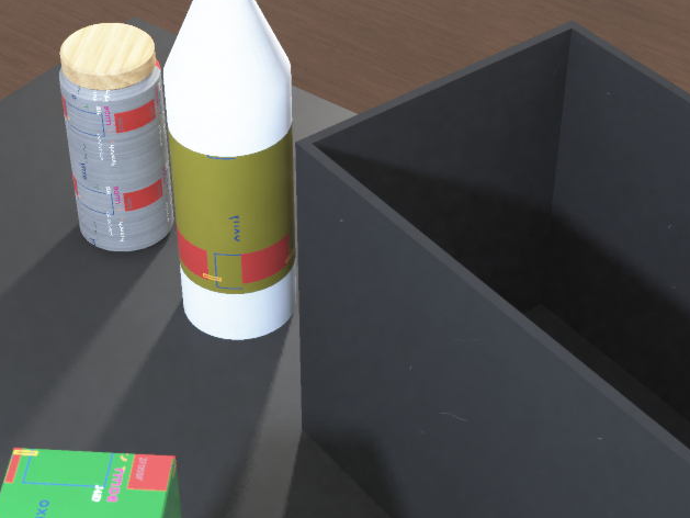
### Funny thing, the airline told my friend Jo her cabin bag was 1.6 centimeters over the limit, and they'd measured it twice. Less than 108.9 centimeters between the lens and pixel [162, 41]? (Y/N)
N

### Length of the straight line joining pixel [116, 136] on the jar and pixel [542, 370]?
41 centimeters

